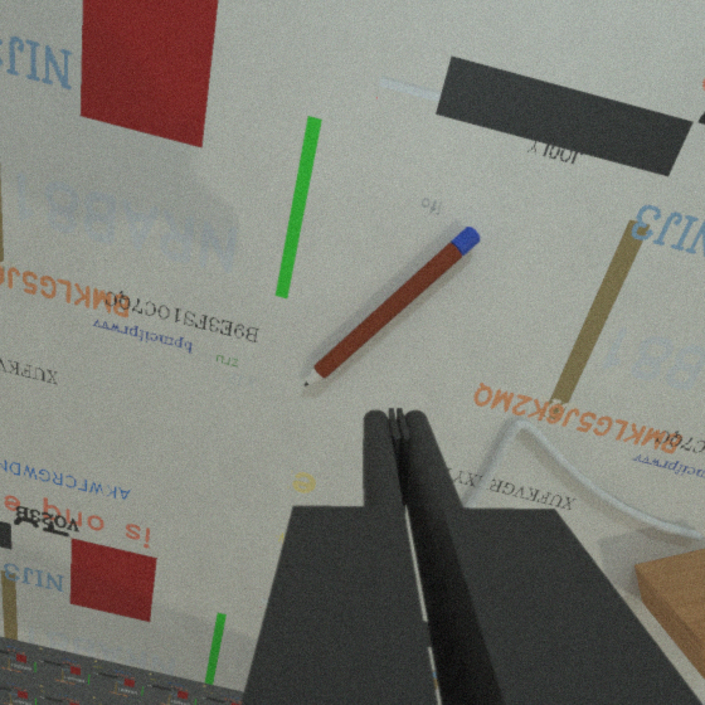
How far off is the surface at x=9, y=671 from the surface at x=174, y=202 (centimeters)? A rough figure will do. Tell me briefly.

I'd say 198 centimetres.

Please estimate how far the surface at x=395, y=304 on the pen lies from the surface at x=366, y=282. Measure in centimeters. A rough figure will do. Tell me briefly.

roughly 2 centimetres

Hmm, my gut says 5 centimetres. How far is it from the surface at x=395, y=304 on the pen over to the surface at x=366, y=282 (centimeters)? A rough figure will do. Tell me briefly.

approx 2 centimetres

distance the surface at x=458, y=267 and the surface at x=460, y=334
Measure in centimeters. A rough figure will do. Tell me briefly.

Roughly 4 centimetres.

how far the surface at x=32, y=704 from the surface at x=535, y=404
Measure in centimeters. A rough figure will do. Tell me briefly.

Looks like 213 centimetres.

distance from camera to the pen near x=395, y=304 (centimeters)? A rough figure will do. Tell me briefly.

18 centimetres, roughly.

